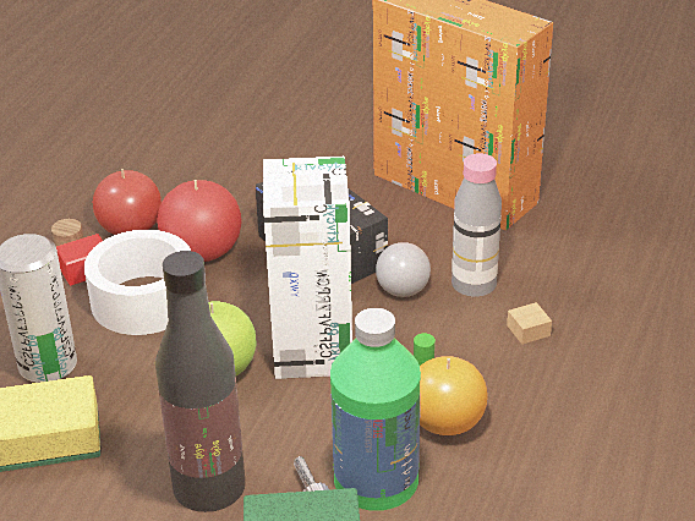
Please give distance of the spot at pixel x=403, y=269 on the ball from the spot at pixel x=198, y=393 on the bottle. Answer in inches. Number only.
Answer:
12.6
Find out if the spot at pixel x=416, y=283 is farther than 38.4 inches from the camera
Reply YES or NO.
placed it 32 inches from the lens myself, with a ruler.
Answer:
NO
